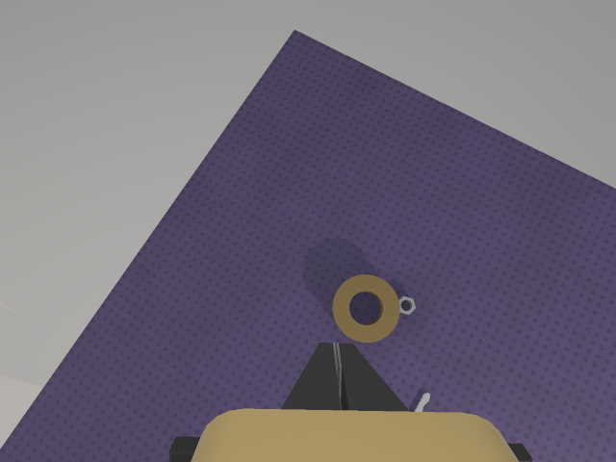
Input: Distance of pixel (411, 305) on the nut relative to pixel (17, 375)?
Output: About 1.442 m
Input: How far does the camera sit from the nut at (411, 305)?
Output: About 0.366 m
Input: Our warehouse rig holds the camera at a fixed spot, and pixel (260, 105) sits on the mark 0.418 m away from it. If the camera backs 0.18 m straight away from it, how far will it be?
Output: 0.598 m
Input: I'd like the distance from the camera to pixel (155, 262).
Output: About 0.386 m
